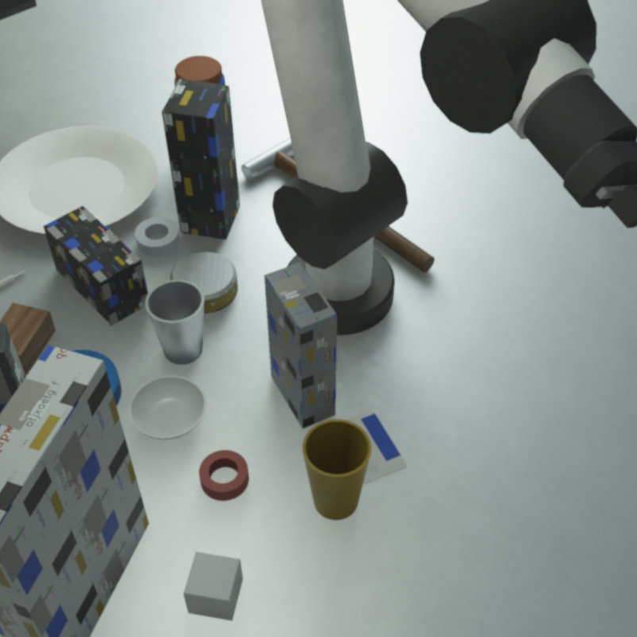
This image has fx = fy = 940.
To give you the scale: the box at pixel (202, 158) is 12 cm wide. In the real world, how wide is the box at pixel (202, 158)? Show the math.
Actual size ≈ 12.0 cm (your figure)
Answer: 12.0 cm
